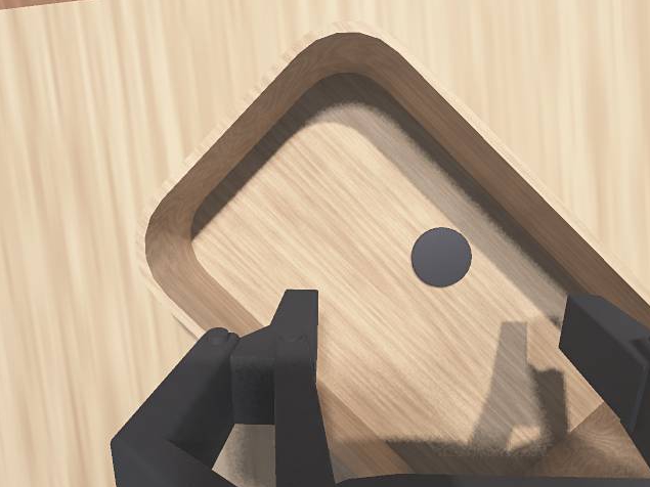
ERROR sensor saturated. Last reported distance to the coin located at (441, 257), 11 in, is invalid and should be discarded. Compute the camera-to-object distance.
Around 6.6 in.
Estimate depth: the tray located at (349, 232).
Around 6.7 in.
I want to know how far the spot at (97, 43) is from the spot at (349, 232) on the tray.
Around 4.2 in.
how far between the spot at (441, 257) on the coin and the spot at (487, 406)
Around 2.2 in.
